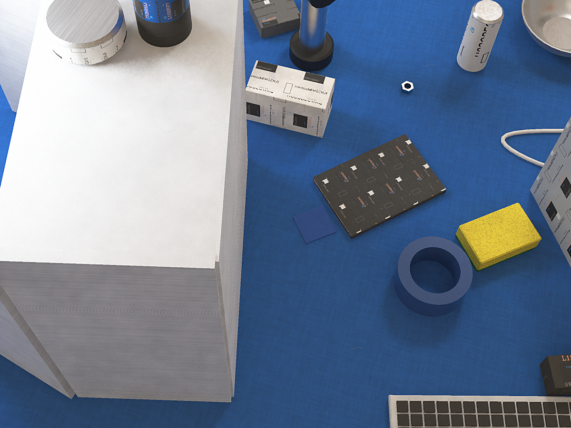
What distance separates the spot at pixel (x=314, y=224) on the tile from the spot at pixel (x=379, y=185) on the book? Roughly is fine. 13 centimetres or so.
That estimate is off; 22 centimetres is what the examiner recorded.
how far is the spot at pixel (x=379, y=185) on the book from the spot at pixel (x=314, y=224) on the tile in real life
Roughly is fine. It comes to 22 centimetres.
